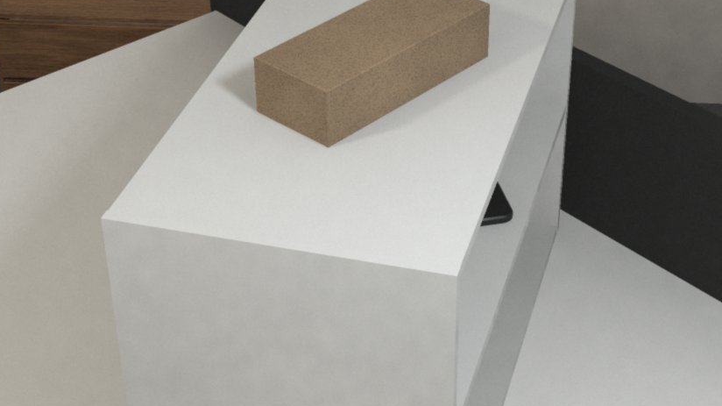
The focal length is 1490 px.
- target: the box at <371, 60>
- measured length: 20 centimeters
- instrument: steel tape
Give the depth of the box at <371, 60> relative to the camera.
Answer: 110.1 centimeters
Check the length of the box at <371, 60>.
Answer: 20 centimeters
